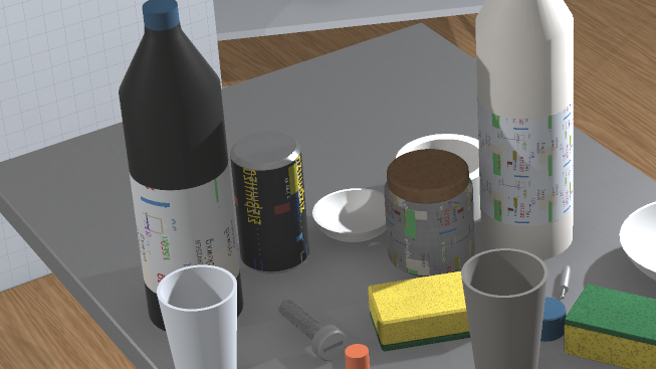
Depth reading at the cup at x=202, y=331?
5.4ft
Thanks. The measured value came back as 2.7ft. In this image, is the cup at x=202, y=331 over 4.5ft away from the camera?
no
